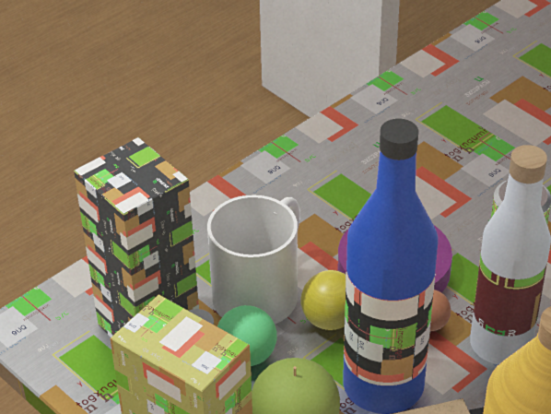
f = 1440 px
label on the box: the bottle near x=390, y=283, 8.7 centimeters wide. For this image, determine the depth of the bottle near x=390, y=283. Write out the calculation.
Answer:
Actual size ~ 8.7 cm, as given
Opposite edges: (347, 264), (435, 268)
Size in pixels = sqrt((435 - 347)**2 + (268 - 264)**2) = 88 px
Distance from the camera = focal length * actual size / size in pixels = 1440 * 8.7 / 88 = 142.4 cm
